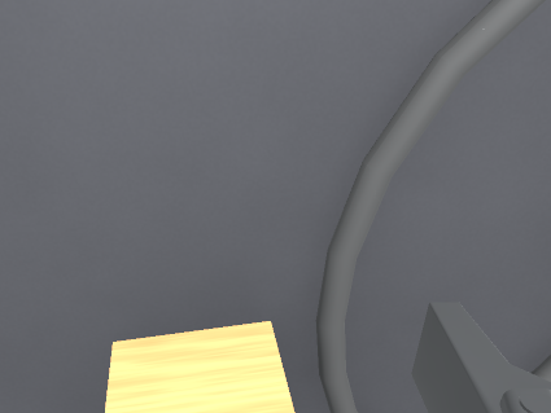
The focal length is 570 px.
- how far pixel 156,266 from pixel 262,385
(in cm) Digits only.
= 3
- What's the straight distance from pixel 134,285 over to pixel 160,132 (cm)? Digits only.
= 4
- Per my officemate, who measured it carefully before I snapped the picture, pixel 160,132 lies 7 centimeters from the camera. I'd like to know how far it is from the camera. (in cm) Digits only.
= 7
